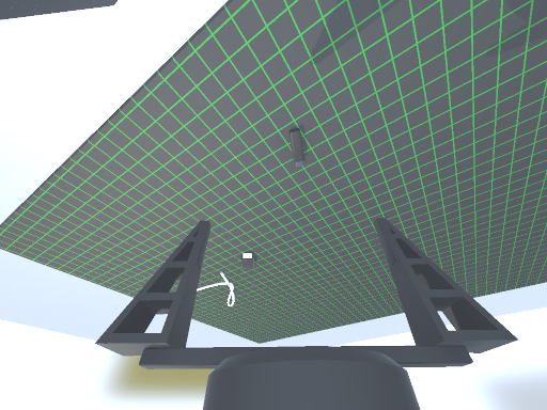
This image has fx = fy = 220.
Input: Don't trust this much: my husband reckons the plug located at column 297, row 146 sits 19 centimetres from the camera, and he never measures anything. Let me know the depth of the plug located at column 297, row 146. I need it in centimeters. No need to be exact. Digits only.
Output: 21
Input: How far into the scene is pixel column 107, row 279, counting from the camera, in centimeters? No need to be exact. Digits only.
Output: 40
